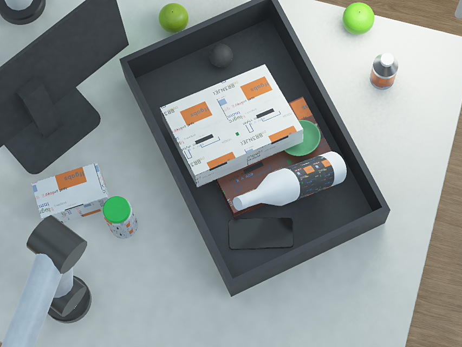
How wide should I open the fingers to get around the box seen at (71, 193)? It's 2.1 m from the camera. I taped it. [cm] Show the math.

Depth = 210.0 cm (as stated)
Edge pixels: (37, 206), (105, 184)
Size in the image = √((105 - 37)² + (206 - 184)²) = 71 px
Focal length ≈ 1140 px
Actual size = depth × size in the image / focal length = 210.0 × 71 / 1140 = 13.1 cm
